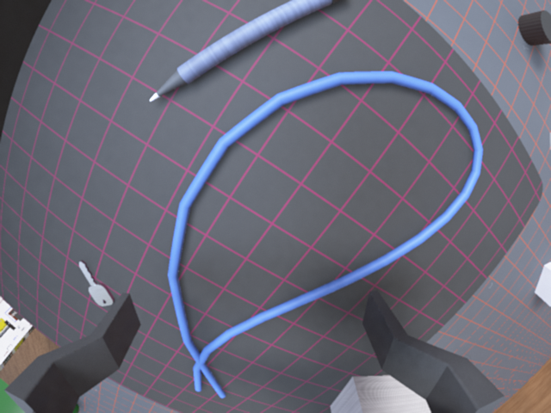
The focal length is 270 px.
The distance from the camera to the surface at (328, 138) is 0.13 m.
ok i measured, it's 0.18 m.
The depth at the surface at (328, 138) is 0.18 m.
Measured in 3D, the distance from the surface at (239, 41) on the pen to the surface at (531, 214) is 0.33 m.
